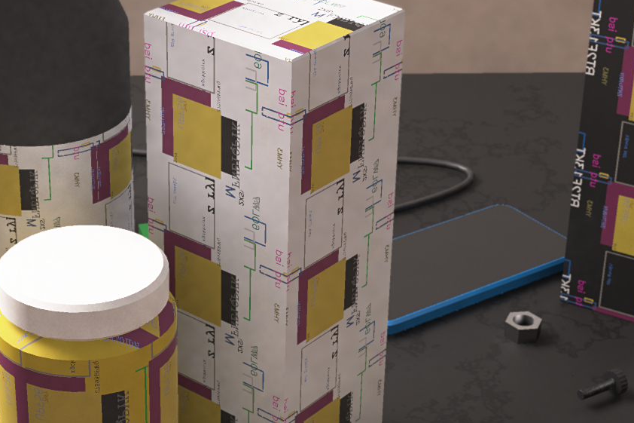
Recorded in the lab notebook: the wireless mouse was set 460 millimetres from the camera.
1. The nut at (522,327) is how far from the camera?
793 millimetres
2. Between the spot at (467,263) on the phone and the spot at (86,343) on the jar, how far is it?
319 millimetres
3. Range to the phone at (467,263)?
848 millimetres
